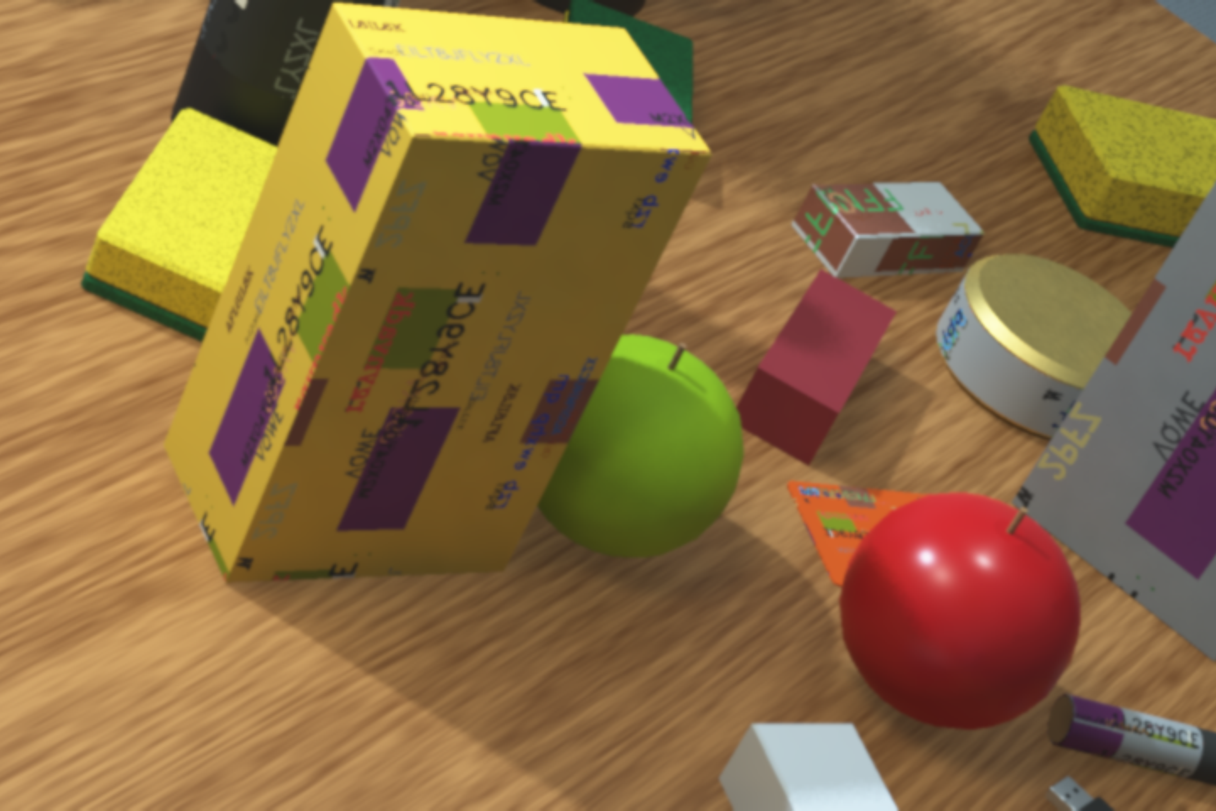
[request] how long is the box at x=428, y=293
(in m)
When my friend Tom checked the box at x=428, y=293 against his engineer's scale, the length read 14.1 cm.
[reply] 0.141m.
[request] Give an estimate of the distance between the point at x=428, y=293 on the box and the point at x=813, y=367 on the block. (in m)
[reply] 0.196m.
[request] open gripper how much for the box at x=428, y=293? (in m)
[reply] 0.089m.
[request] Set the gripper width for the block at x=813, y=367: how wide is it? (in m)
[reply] 0.025m.
